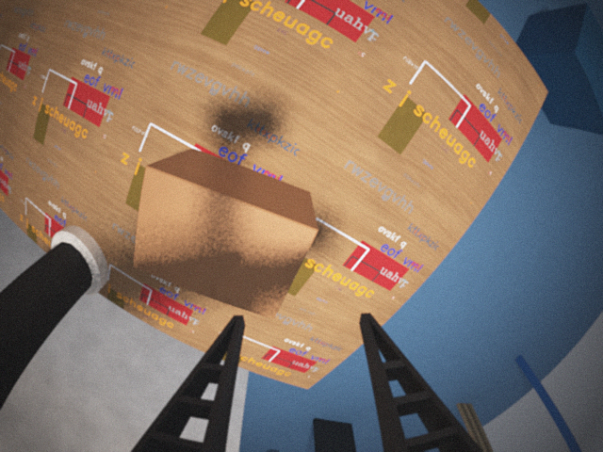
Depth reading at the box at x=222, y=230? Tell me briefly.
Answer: The box at x=222, y=230 has a depth from the camera of 5.6 inches.
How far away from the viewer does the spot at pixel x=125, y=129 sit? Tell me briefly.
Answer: The distance from the camera to the spot at pixel x=125, y=129 is 7.3 inches.
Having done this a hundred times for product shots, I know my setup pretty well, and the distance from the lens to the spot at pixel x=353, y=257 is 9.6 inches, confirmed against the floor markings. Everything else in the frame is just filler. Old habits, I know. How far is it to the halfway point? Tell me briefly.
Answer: It works out to 4.8 inches.
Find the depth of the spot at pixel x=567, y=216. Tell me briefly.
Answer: The z-distance from the camera to the spot at pixel x=567, y=216 is 38.9 inches.
